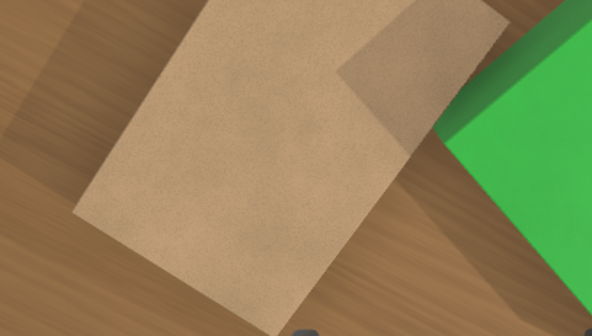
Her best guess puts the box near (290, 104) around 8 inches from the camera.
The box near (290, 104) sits 16.4 inches from the camera.
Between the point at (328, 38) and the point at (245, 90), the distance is 2.1 inches.
